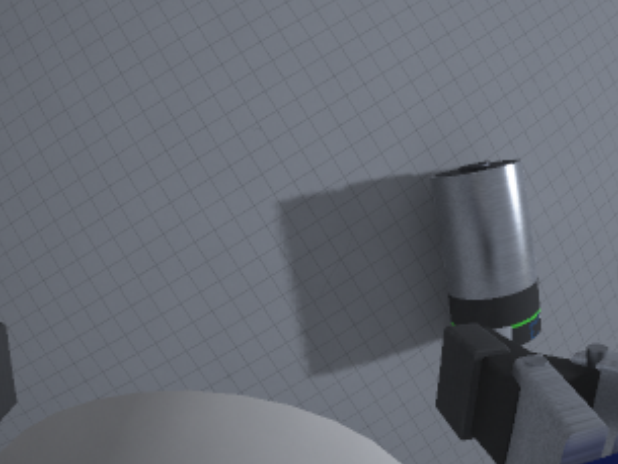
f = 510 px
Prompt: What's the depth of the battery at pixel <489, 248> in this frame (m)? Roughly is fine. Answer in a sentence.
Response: The camera is 0.16 m from the battery at pixel <489, 248>.

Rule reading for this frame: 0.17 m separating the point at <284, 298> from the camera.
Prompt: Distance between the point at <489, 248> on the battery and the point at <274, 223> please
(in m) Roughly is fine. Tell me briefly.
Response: Straight line: 0.07 m.

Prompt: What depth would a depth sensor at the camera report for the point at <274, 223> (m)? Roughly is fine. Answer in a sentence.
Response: The depth is 0.17 m.

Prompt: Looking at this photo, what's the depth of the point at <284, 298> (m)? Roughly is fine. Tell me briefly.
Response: 0.17 m from the camera.

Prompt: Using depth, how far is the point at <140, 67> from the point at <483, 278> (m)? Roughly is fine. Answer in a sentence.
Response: I get 0.13 m.

